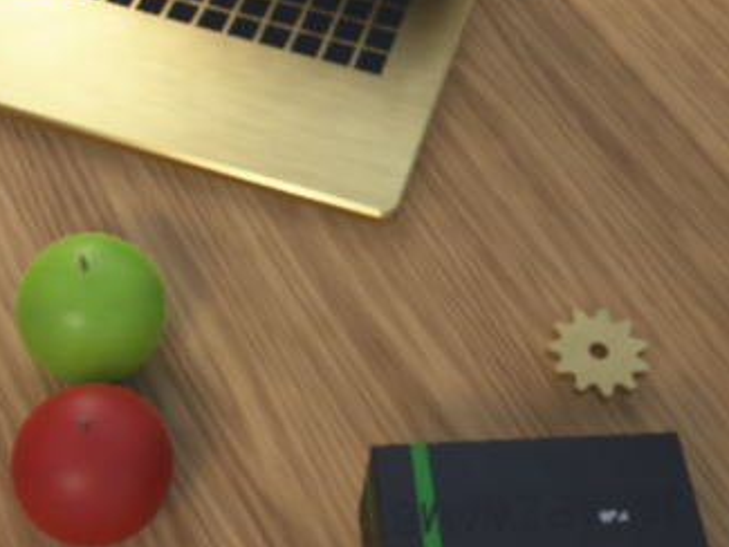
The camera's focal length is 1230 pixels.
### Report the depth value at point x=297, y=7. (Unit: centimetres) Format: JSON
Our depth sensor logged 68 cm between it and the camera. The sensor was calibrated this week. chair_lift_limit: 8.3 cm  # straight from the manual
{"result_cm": 68}

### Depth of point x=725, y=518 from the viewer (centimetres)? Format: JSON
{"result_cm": 54.7}

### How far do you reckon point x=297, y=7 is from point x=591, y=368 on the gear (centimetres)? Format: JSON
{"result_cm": 25.9}

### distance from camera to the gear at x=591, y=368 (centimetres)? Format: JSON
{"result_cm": 57.4}

